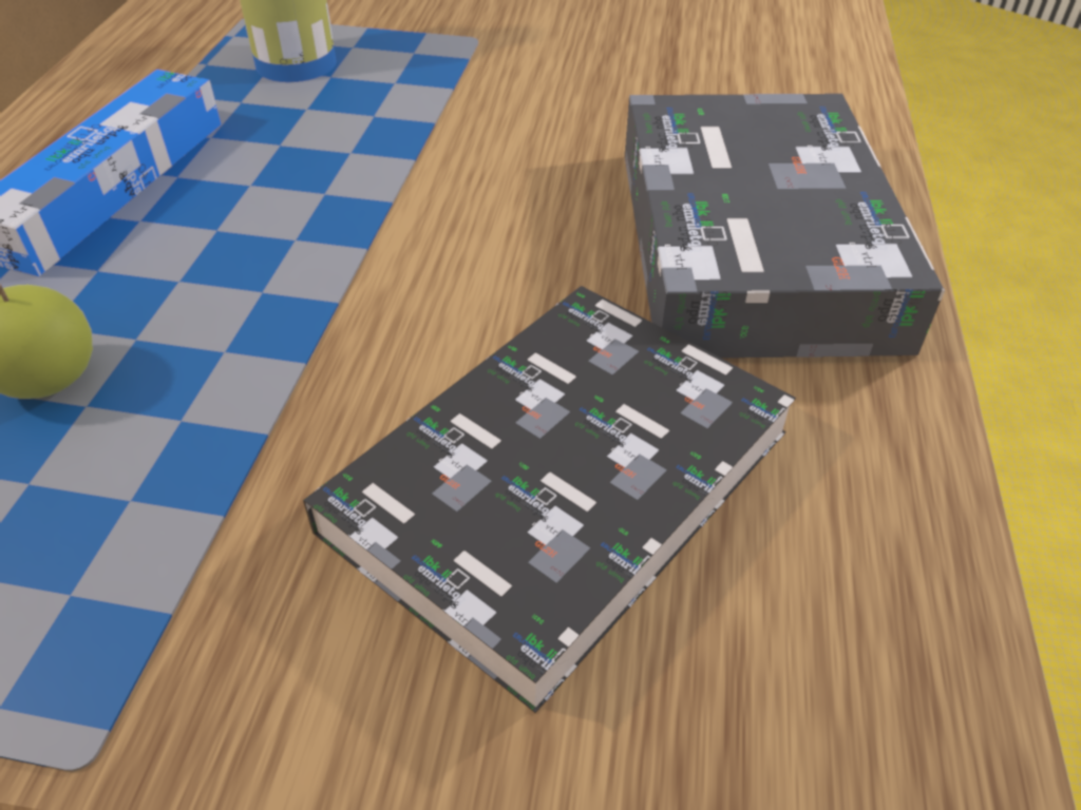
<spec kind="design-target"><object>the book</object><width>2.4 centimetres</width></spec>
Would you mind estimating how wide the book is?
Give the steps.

Distance ≈ 44.1 cm
Endpoints: (458, 380), (666, 565)
Span in the image = √((666 − 458)² + (565 − 380)²) = 278 px
Focal length ≈ 920 px
True span = distance × span in the image ÷ focal length = 44.1 × 278 ÷ 920 = 13.3 cm
